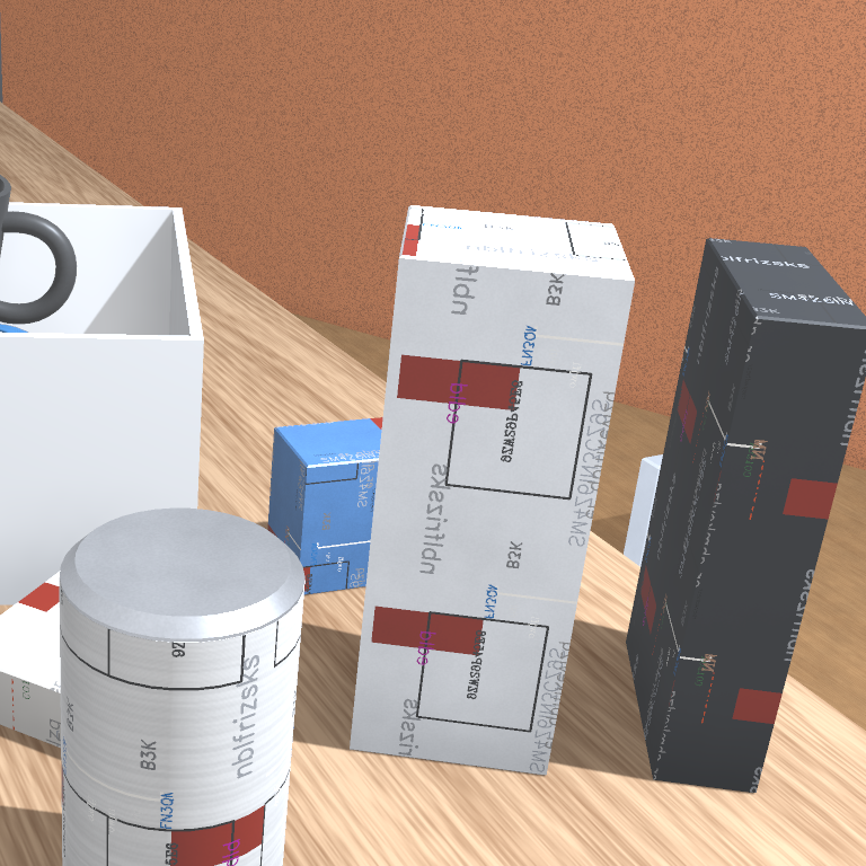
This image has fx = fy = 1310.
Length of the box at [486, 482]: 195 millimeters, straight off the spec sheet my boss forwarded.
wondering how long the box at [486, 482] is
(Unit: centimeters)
19.5 centimetres.
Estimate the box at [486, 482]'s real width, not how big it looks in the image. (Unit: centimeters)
About 7.1 centimetres.
